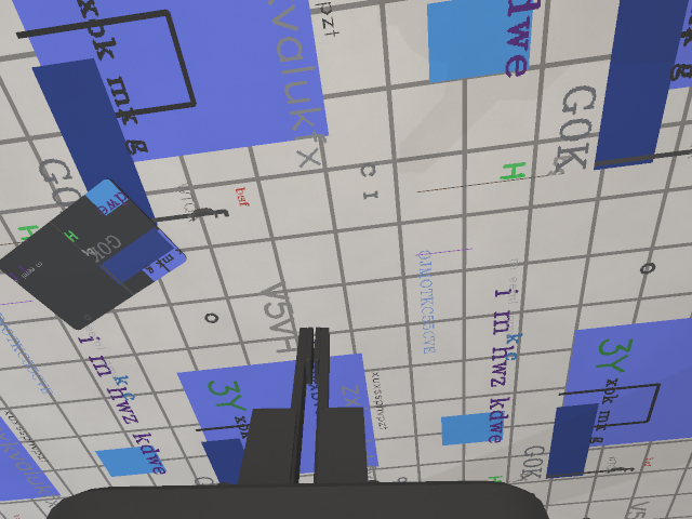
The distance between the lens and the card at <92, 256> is 23 cm.
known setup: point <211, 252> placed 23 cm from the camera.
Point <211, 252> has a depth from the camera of 23 cm.
